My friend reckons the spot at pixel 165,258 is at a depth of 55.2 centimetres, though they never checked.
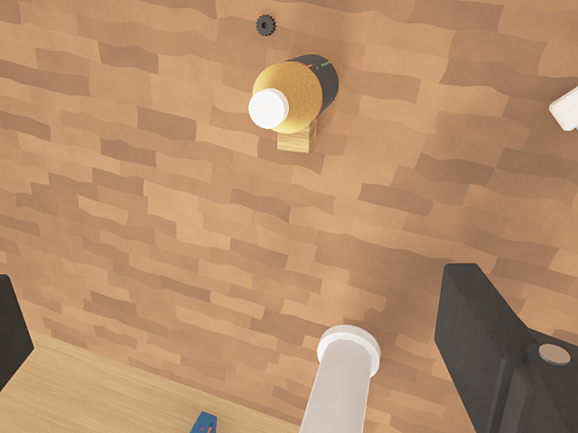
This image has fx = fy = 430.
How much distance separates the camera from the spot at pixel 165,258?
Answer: 65.8 centimetres
